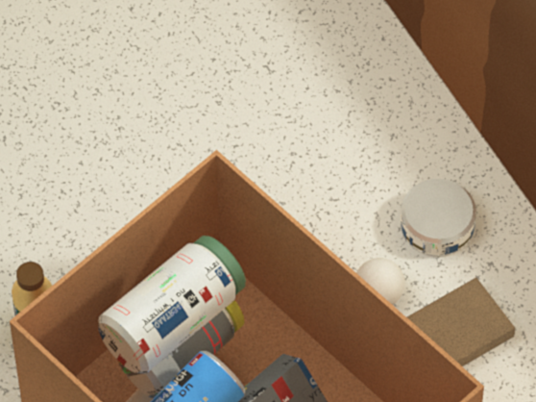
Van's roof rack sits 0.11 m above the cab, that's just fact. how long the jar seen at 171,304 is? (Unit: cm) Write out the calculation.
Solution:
Distance: about 355.2 cm
Endpoints: (112, 353), (231, 254)
Size in pixels = sqrt((231 - 112)^2 + (353 - 254)^2) = 155 px
Focal length: about 3370 px
Actual size = distance * size in pixels / focal length = 355.2 * 155 / 3370 = 16.3 cm
